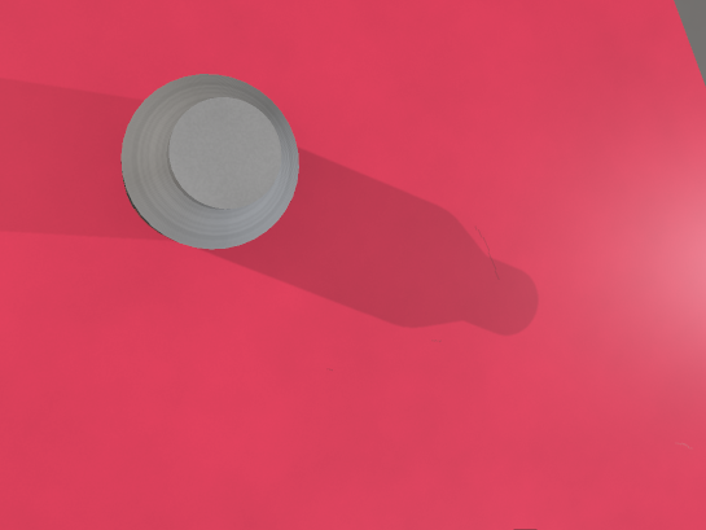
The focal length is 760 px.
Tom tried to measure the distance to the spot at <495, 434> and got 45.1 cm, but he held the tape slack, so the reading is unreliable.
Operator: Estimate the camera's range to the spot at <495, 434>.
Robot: Approximately 35.7 cm.
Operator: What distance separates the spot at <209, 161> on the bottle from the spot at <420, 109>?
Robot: Close to 15.5 cm.
